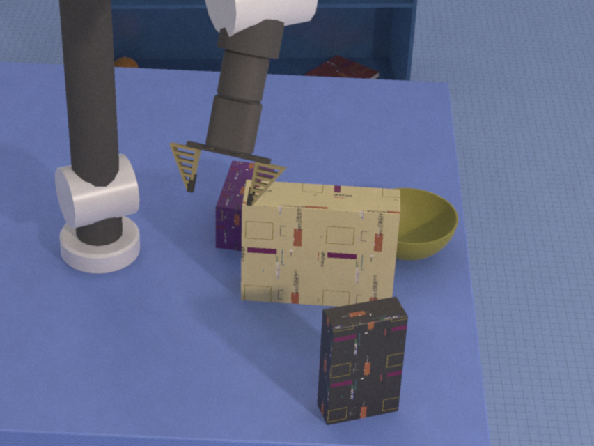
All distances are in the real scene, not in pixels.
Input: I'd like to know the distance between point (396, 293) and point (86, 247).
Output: 0.46 m
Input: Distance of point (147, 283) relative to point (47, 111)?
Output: 0.52 m
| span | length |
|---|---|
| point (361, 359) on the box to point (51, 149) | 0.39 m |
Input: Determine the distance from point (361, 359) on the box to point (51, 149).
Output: 0.39 m
